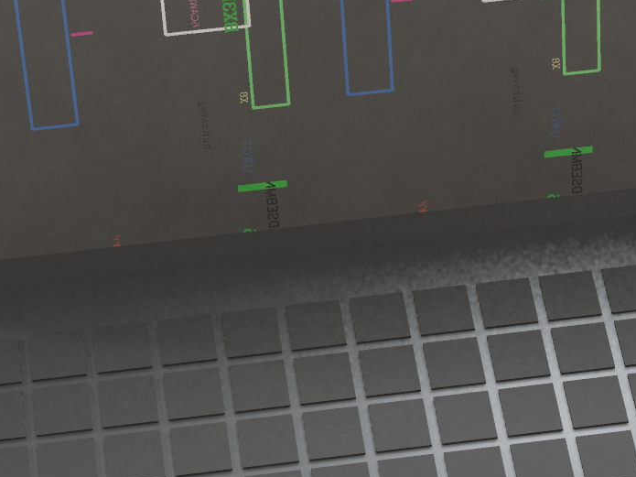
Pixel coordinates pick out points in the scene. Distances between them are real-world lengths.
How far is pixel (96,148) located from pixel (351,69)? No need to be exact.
8 cm
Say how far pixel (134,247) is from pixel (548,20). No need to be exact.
14 cm
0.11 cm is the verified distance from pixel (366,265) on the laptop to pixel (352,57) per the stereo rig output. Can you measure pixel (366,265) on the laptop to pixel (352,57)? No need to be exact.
0.11 cm can't be right. It looks like about 7 cm.
